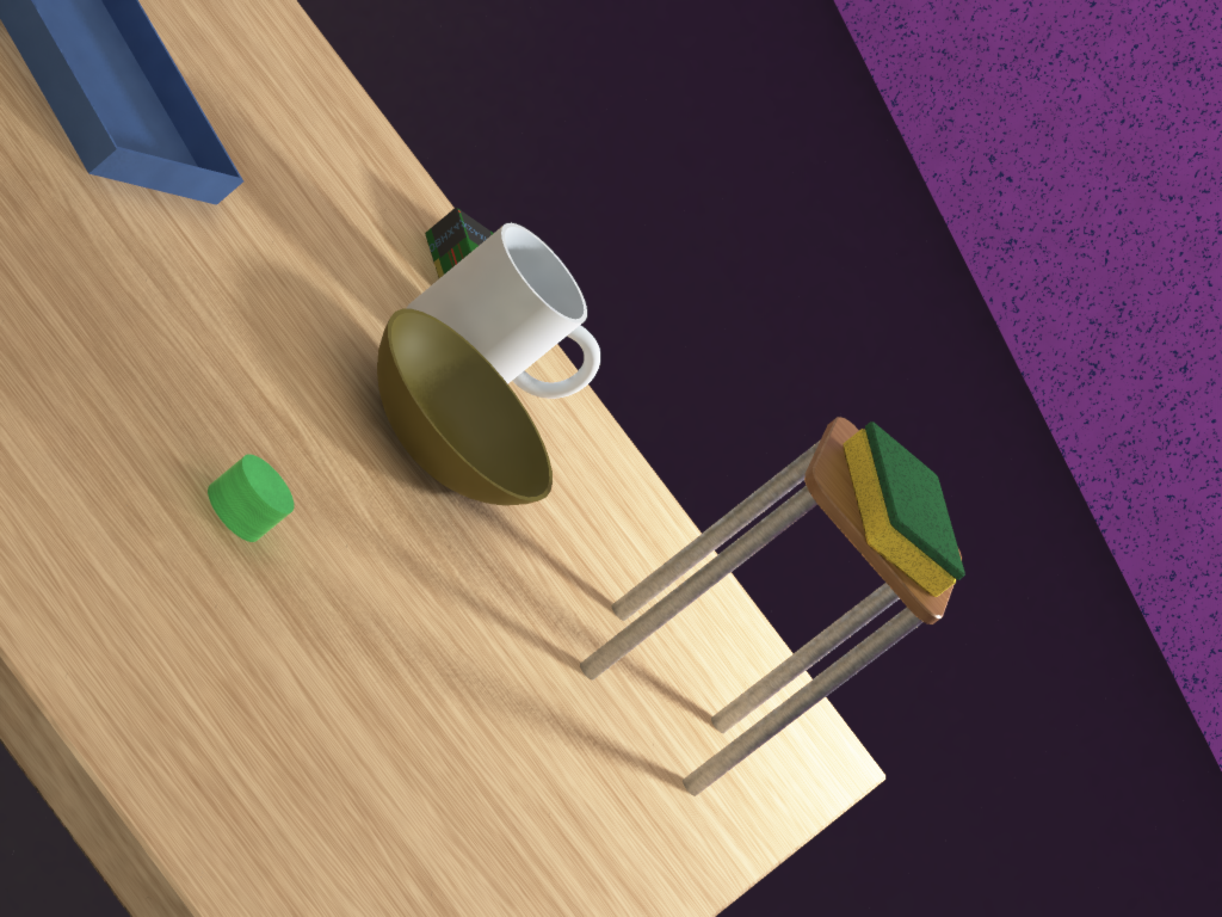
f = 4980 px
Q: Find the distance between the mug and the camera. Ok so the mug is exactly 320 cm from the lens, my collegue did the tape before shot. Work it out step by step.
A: Depth = 320.0 cm (from the question)
So the depth is 320.0 cm.
